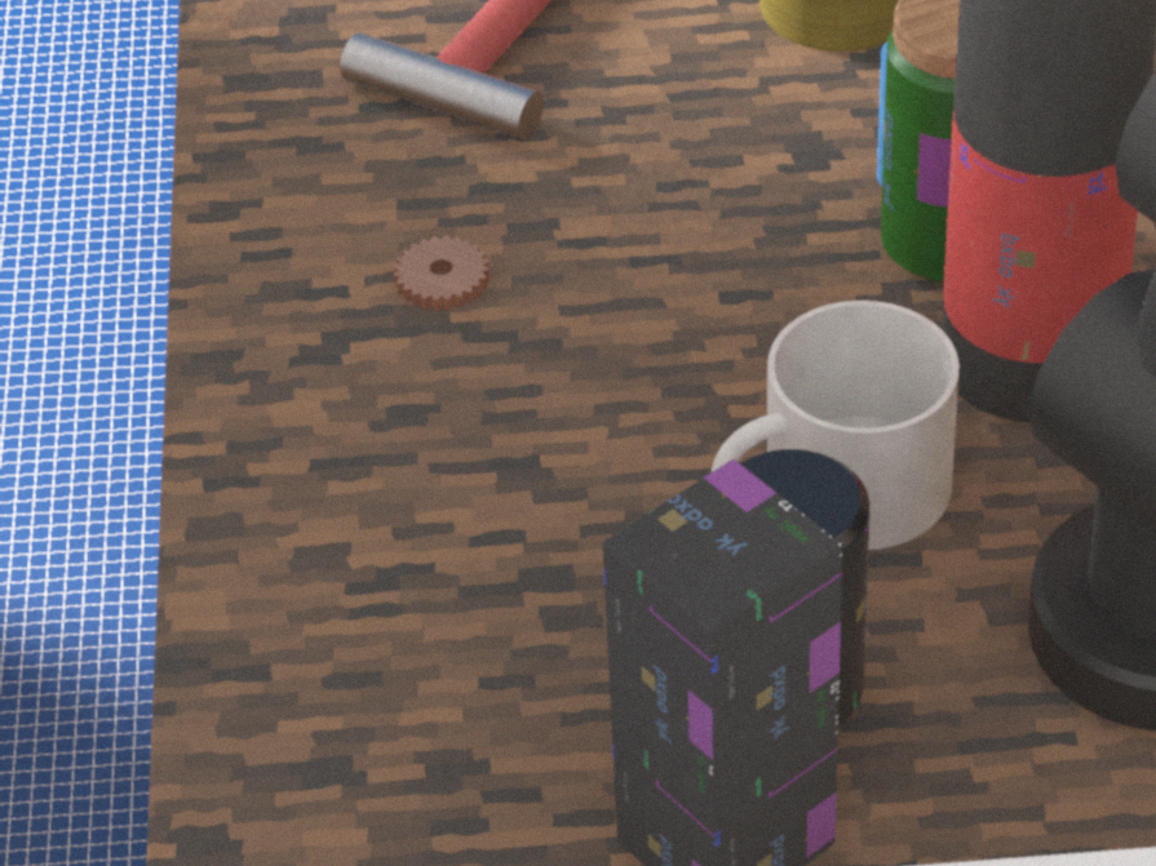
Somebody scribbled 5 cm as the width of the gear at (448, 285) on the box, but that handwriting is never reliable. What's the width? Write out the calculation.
Depth ≈ 165.6 cm
Endpoints: (394, 273), (488, 273)
Size in the image = 488 - 394 = 94 px
Focal length ≈ 3300 px
Physical size = depth × size in the image / focal length = 165.6 × 94 / 3300 = 4.7 cm
